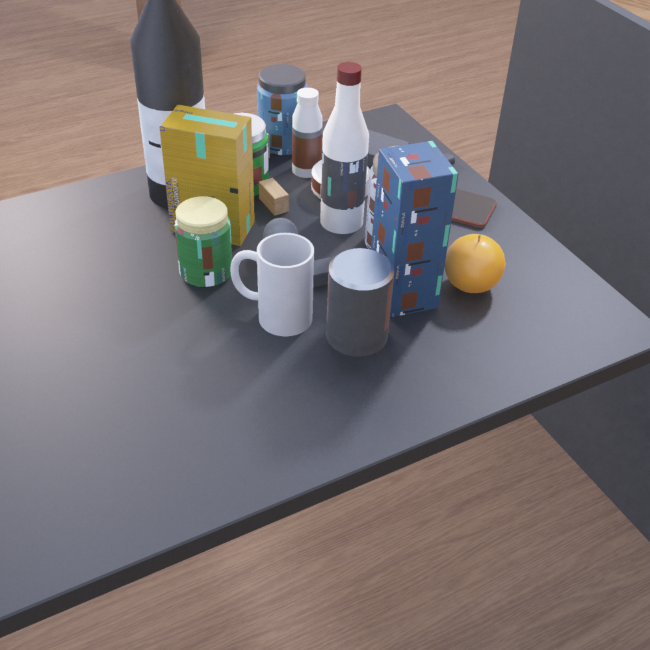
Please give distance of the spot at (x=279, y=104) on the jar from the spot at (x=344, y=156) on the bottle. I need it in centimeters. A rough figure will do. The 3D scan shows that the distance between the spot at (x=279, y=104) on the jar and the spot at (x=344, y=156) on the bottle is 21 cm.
21 cm
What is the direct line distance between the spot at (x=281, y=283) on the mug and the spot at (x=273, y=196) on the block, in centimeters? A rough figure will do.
~25 cm
